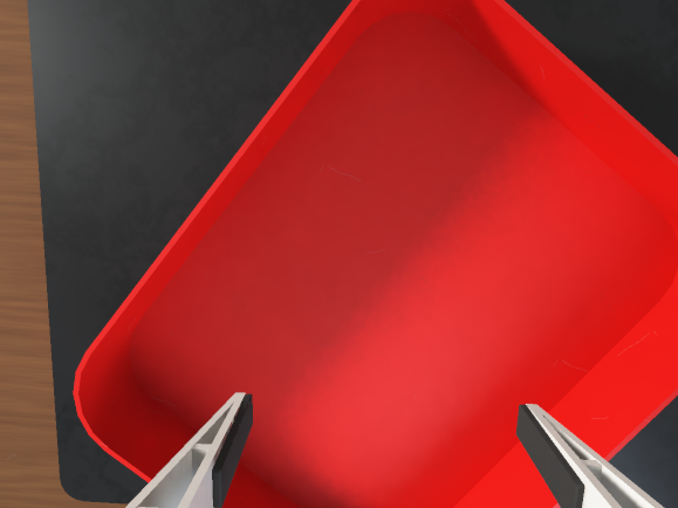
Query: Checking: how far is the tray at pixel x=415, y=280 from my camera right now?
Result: 9 in
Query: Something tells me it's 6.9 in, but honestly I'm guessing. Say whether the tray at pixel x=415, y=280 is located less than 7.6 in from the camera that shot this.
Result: no
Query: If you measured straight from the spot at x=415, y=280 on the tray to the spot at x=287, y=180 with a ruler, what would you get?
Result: 3.1 in
